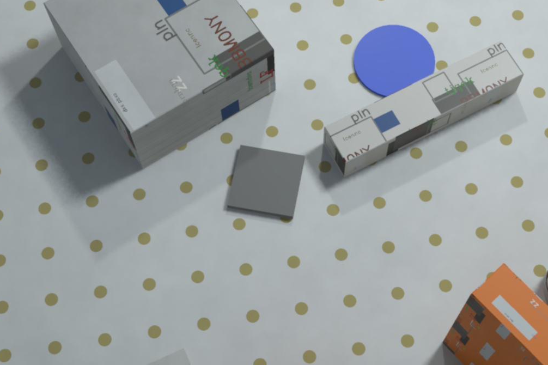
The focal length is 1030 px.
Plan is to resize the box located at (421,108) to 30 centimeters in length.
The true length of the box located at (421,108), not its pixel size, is 21.2 centimeters.
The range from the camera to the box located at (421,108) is 103.2 centimeters.
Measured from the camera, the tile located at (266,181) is 103.7 centimeters away.
